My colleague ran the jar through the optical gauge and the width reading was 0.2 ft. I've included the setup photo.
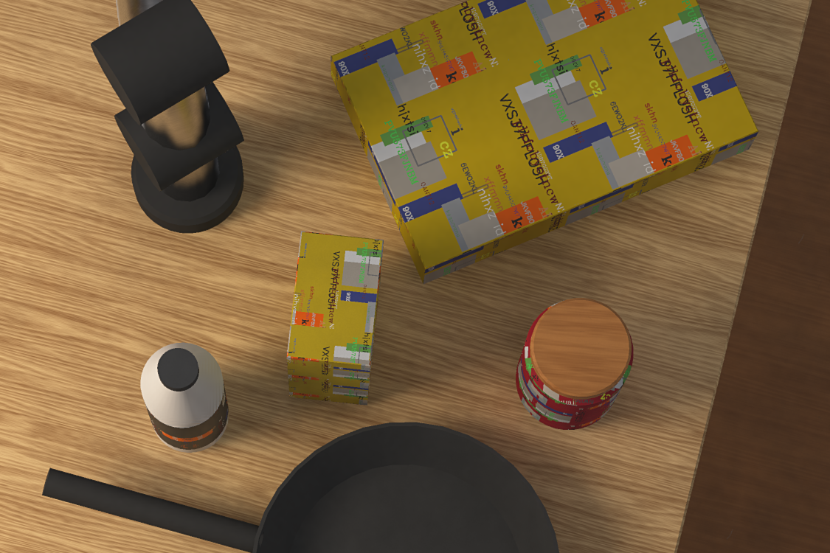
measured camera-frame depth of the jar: 5.5 ft
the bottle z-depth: 5.4 ft
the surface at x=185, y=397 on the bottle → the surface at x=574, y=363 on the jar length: 0.7 ft
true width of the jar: 0.2 ft
